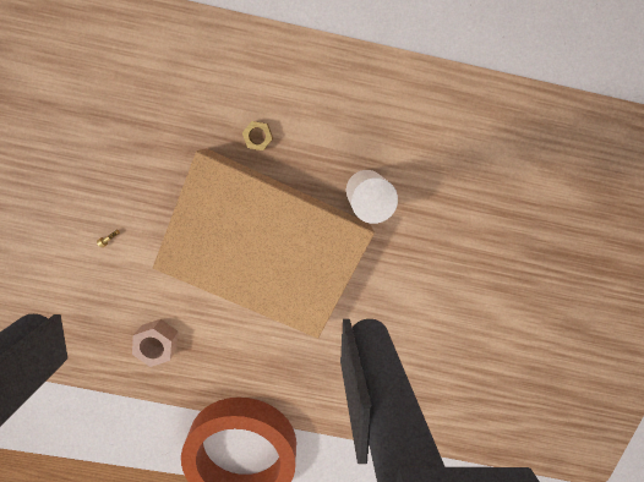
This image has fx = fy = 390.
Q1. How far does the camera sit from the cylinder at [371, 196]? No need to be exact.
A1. The depth is 26 cm.

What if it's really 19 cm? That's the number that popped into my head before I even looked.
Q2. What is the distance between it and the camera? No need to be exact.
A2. I'd say 26 cm.

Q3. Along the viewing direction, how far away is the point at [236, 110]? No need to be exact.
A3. About 28 cm from the camera.

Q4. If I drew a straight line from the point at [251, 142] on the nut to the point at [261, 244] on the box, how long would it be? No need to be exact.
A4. Roughly 7 cm in a straight line.

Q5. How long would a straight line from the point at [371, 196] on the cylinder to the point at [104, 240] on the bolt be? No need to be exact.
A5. Close to 21 cm.

